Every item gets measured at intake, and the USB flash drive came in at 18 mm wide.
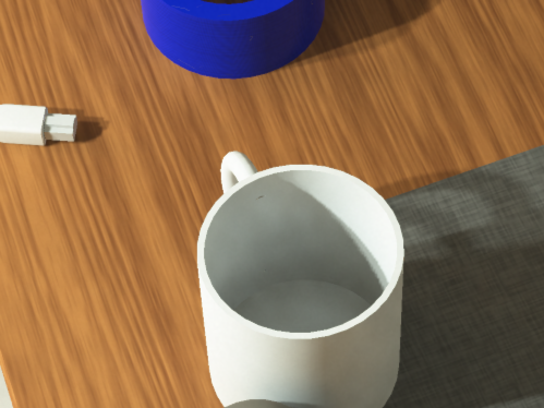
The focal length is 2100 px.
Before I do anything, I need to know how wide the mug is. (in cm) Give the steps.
Distance from the camera ≈ 92.1 cm
Edges: (201, 292), (401, 301)
Span in pixels = sqrt((401 - 201)^2 + (301 - 292)^2) = 200 px
Real span = distance from the camera * span in pixels / focal length = 92.1 * 200 / 2100 = 8.8 cm
